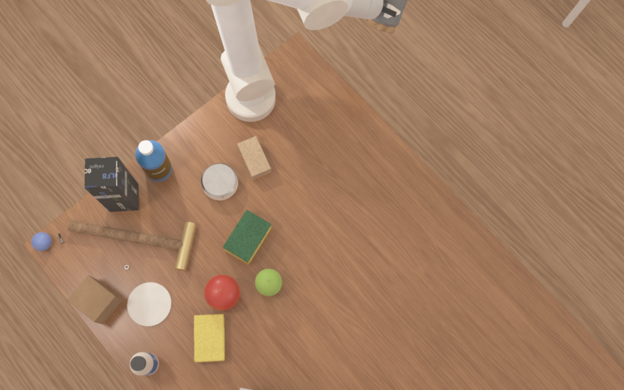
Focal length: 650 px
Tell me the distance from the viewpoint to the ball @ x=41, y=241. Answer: The z-distance from the camera to the ball @ x=41, y=241 is 1.46 meters.
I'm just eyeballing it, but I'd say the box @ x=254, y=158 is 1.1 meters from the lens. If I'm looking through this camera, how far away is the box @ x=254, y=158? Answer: Along the camera's viewing axis, the box @ x=254, y=158 is 1.54 meters out.
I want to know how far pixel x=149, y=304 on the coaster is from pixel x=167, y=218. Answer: The distance from pixel x=149, y=304 on the coaster to pixel x=167, y=218 is 0.2 meters.
